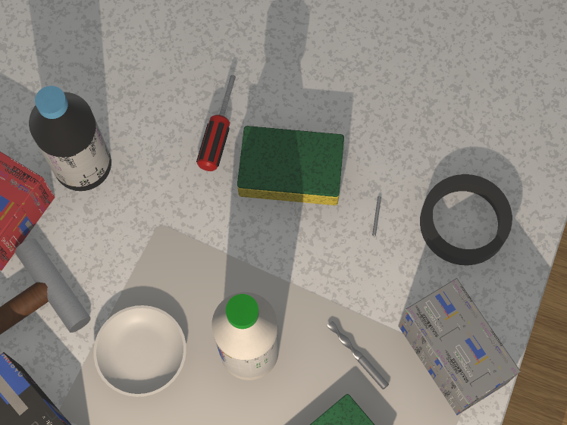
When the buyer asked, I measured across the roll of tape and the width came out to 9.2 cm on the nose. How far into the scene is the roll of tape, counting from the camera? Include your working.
True span: about 9.2 cm (as stated)
Opposite edges: (427, 195), (502, 243)
Apparent span = sqrt((502 - 427)^2 + (243 - 195)^2) = 89 px
Focal length: about 1080 px
Distance = focal length * true span / apparent span = 1080 * 9.2 / 89 = 111.6 cm
